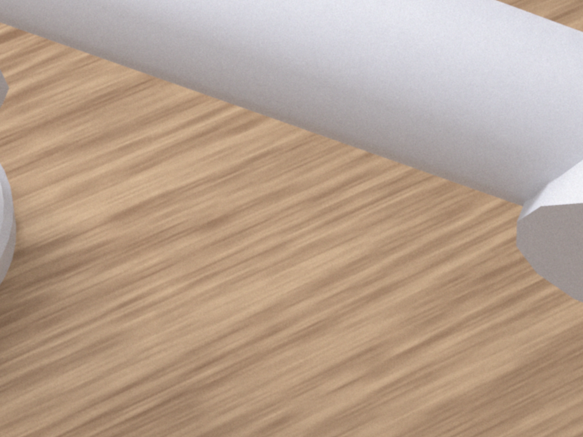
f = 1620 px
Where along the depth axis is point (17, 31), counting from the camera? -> I'd say 81.2 centimetres.
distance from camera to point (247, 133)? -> It's 80.4 centimetres away.
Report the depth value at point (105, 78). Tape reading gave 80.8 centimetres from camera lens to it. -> You said it's 80.8 centimetres.
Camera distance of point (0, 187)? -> 74.2 centimetres.
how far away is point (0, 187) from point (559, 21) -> Straight line: 30.6 centimetres.
